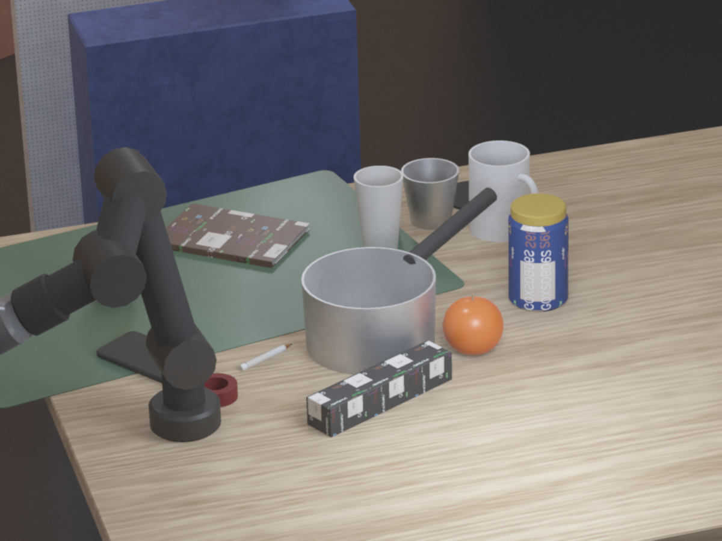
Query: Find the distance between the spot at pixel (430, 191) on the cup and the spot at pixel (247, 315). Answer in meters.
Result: Around 0.34 m.
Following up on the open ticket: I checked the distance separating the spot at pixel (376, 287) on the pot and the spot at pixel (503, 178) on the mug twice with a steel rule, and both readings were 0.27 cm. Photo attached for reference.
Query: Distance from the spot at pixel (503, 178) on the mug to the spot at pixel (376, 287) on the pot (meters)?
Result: Roughly 0.27 m. The 0.27 cm figure must have the wrong number or unit.
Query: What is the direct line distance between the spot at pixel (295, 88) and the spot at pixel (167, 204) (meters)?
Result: ~0.33 m
